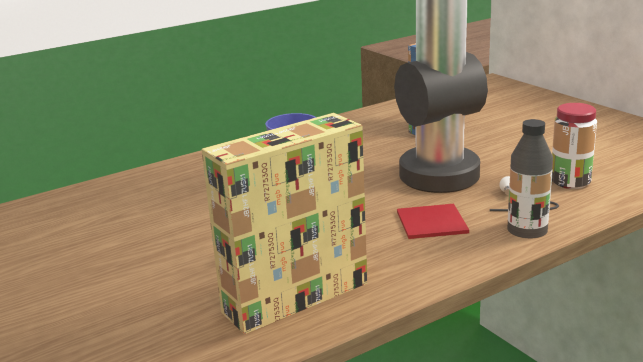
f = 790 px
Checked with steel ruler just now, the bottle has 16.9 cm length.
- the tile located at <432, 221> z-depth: 116.5 cm
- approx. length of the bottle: 16.9 cm
